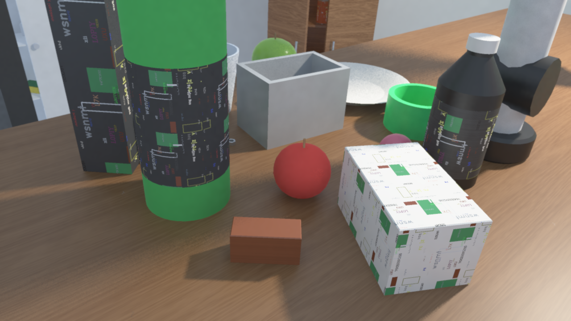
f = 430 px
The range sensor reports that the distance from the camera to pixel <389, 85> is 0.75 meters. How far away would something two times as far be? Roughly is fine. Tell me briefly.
That would be 1.5 meters.
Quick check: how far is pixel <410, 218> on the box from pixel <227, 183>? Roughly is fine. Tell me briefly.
The distance from pixel <410, 218> on the box to pixel <227, 183> is 0.19 meters.
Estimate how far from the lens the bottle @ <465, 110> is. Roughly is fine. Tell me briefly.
The z-distance from the camera to the bottle @ <465, 110> is 0.45 meters.
